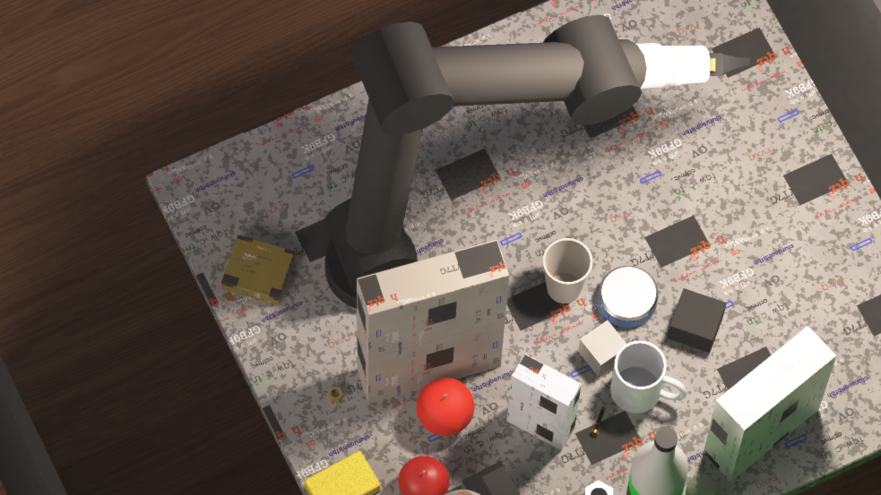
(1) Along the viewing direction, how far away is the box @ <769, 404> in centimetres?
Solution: 524
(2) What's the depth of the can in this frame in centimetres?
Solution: 549
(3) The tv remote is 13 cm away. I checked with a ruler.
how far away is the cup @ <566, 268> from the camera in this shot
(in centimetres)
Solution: 552
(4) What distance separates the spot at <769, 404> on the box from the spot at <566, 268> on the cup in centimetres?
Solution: 43
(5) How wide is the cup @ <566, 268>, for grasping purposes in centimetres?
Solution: 7
